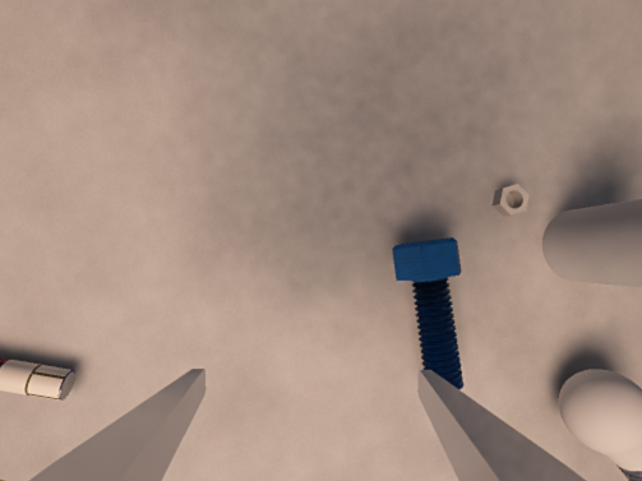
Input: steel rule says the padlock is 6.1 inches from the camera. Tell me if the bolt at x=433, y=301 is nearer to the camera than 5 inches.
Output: No
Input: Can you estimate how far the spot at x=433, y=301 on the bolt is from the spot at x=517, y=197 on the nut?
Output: About 3.3 inches
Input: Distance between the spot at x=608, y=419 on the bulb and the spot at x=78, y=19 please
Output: About 13.3 inches
